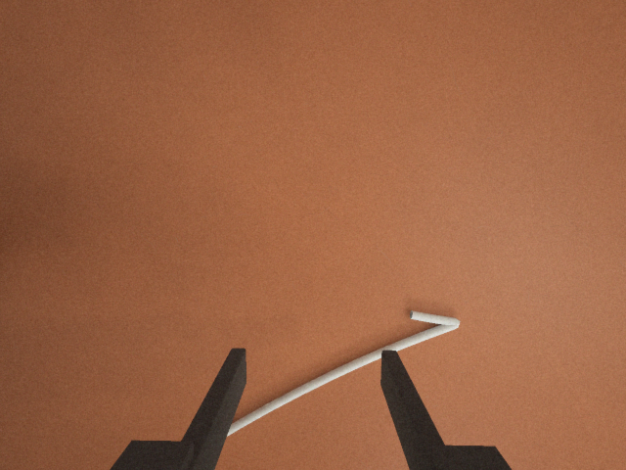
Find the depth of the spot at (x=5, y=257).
Around 24.2 centimeters
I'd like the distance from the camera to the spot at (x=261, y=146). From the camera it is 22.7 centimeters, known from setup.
22.7 centimeters
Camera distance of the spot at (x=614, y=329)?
Around 23.8 centimeters
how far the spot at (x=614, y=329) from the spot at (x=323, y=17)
Around 29.6 centimeters
